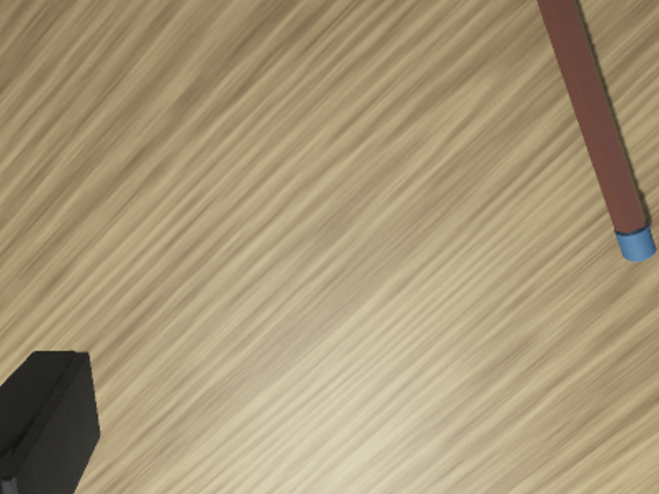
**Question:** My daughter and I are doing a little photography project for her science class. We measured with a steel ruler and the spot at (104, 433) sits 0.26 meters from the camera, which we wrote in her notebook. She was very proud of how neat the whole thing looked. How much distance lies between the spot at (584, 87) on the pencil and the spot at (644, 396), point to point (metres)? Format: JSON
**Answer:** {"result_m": 0.13}

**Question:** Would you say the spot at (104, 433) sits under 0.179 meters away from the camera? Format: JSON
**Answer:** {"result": false}

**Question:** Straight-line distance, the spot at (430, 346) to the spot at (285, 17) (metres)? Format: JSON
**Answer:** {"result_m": 0.131}

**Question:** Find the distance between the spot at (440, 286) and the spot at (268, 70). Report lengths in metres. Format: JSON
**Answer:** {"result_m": 0.099}

